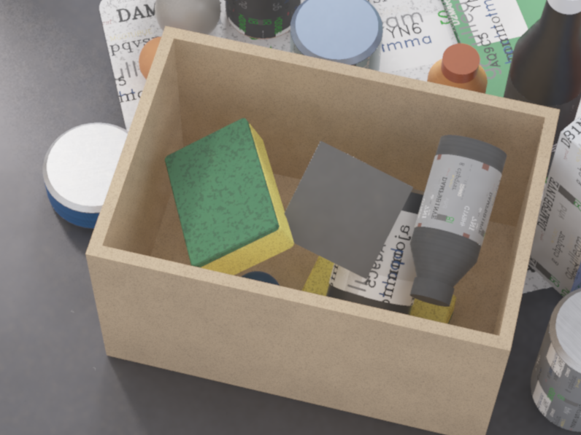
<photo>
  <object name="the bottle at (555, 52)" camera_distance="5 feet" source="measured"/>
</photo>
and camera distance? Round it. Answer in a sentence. It's 5 feet.
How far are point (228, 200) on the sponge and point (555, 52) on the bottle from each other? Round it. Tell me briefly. 1 foot
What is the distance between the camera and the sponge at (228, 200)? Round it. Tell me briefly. 5 feet.
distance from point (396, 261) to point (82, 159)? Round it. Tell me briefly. Straight line: 1 foot.
